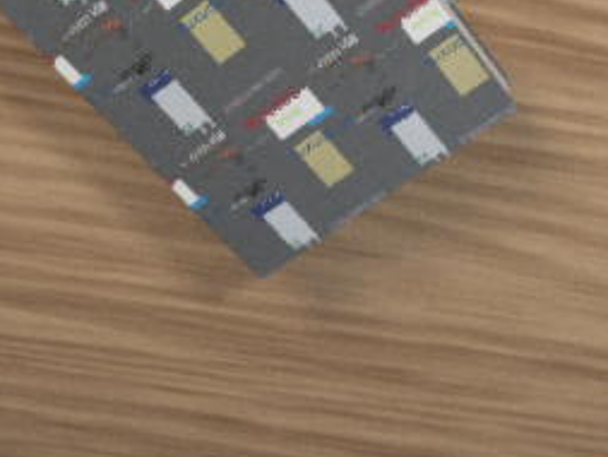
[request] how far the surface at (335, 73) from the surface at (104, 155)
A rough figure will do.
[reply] 11 cm.
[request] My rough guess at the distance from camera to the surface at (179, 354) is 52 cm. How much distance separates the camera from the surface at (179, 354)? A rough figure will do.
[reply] 48 cm.
